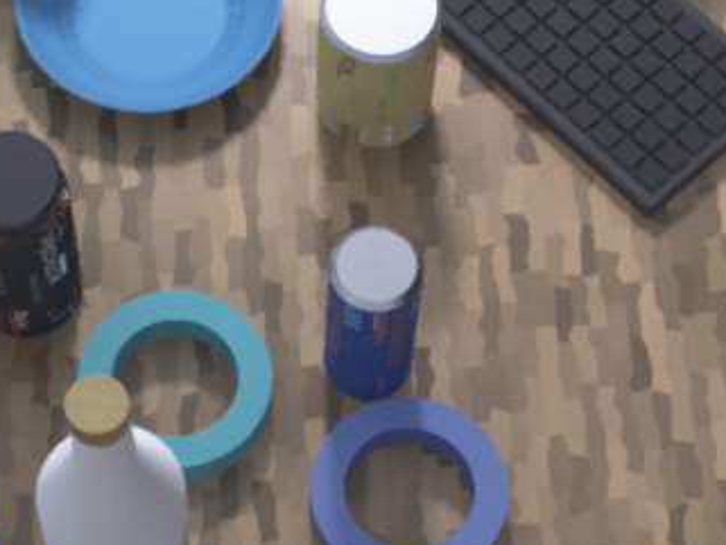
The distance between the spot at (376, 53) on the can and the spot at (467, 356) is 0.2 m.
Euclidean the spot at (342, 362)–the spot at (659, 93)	0.3 m
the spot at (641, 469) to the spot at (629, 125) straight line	0.2 m
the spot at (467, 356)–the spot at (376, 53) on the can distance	0.2 m
